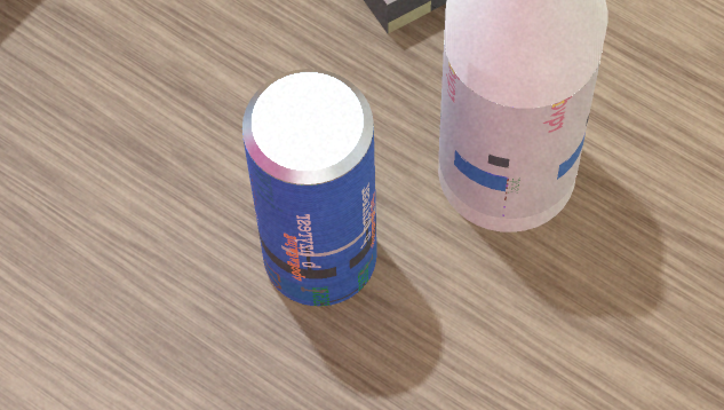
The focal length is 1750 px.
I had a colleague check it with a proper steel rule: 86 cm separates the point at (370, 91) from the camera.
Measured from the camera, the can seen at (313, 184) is 69 cm away.
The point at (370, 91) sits 86 cm from the camera.
